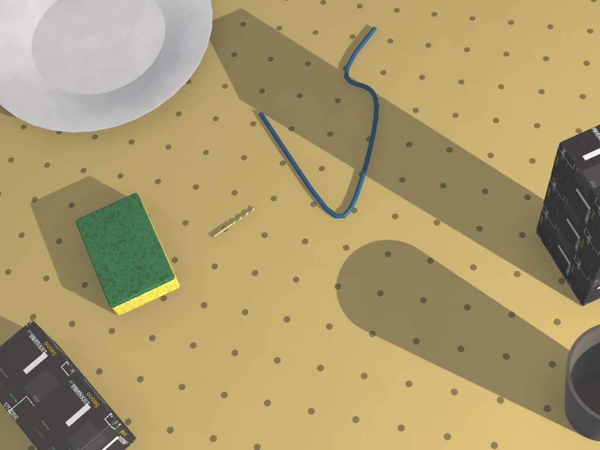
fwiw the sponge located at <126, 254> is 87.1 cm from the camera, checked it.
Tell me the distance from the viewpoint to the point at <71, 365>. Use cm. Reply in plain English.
Relative to the camera, the point at <71, 365> sits at a depth of 79.9 cm.
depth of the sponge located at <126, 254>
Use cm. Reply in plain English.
The camera is separated from the sponge located at <126, 254> by 87.1 cm.
